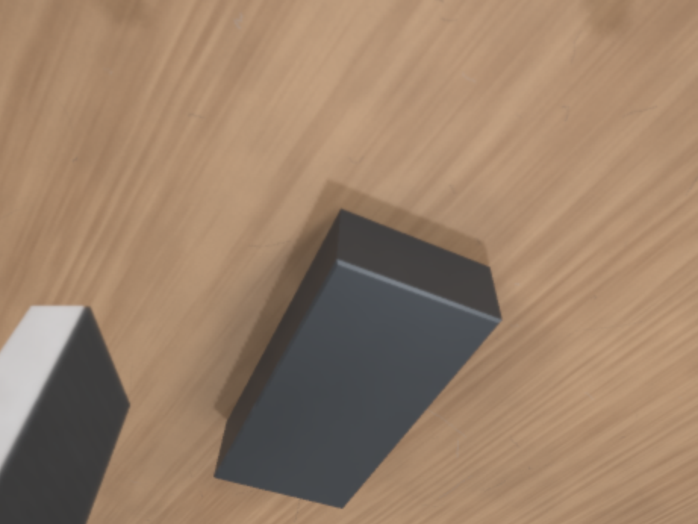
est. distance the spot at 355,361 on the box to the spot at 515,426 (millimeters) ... 90
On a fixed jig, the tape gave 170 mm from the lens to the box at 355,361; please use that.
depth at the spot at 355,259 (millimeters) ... 151
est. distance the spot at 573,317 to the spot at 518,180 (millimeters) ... 56
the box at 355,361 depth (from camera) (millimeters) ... 170
